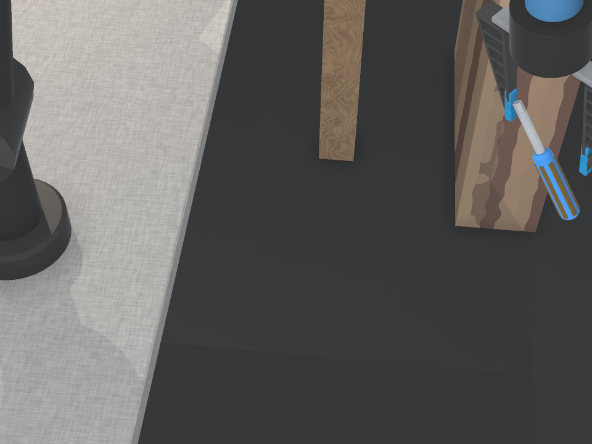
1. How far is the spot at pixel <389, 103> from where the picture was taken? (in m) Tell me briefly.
The camera is 2.33 m from the spot at pixel <389, 103>.
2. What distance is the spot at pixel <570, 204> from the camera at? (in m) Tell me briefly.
The spot at pixel <570, 204> sits about 0.9 m away.
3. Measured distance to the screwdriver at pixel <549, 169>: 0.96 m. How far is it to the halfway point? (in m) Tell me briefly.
That would be 0.48 m.
